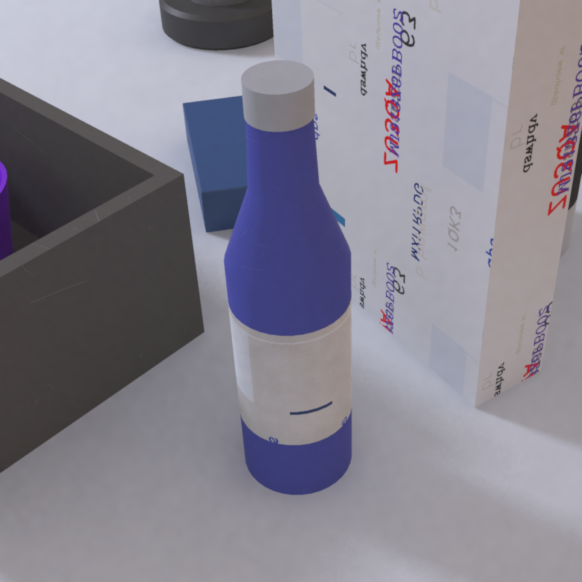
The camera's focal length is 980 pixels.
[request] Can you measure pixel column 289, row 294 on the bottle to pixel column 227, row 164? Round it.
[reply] roughly 0.3 meters
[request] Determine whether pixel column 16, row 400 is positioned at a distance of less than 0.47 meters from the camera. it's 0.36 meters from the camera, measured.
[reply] yes
